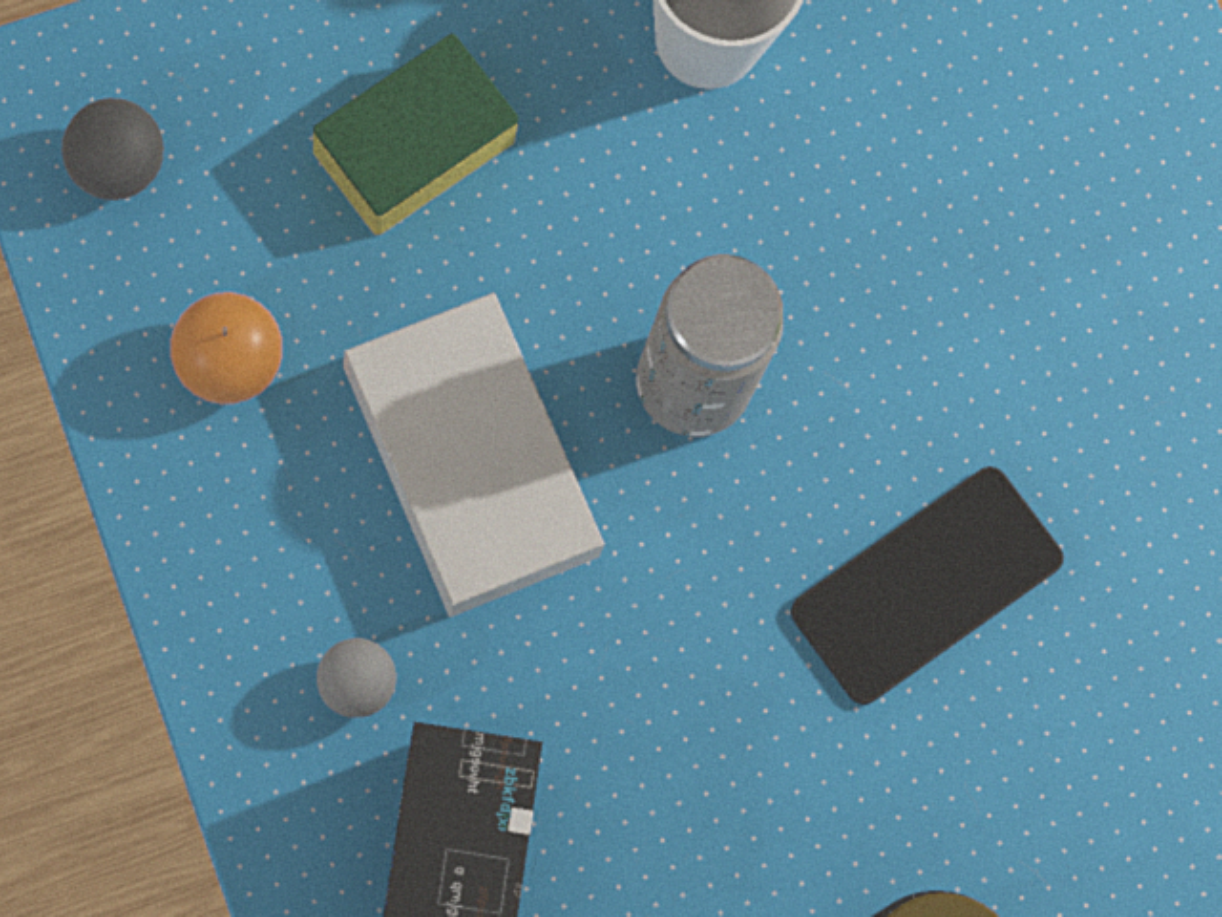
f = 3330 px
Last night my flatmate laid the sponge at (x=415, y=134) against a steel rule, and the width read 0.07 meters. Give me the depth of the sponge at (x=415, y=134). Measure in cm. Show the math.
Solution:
True size = 7.0 cm (as stated)
Opposite edges: (380, 82), (451, 186)
Size in pixels = √((451 - 380)² + (186 - 82)²) = 126 px
Depth = focal length × true size / size in pixels = 3330 × 7.0 / 126 = 185.0 cm
